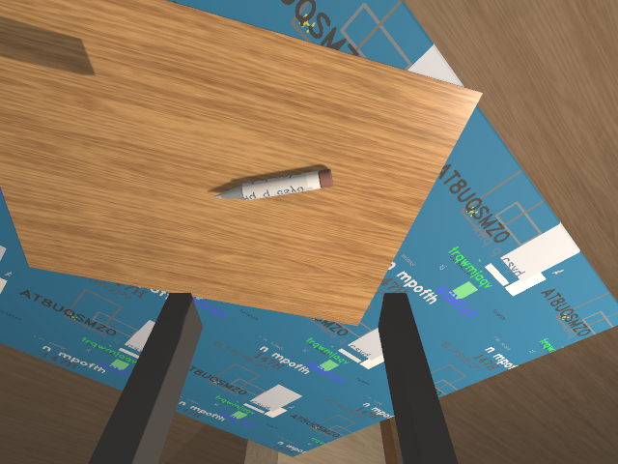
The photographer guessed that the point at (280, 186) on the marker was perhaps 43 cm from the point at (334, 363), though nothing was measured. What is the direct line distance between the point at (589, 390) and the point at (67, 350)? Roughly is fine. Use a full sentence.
From the point at (589, 390) to the point at (67, 350) it is 281 cm.

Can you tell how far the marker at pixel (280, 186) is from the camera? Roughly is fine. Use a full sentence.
In camera coordinates, the marker at pixel (280, 186) has a depth of 30 cm.

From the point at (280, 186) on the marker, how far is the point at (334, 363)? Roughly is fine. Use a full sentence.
In the real scene, the point at (280, 186) on the marker and the point at (334, 363) are separated by 32 cm, point to point.

